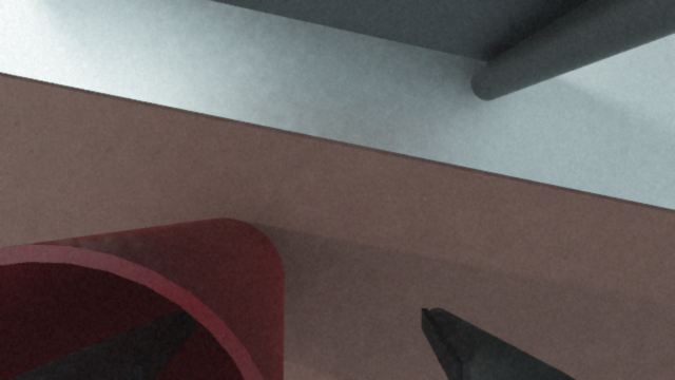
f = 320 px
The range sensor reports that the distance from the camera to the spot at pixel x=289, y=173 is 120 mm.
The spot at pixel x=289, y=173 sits 120 mm from the camera.
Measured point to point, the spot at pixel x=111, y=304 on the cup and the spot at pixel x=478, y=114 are 704 mm apart.
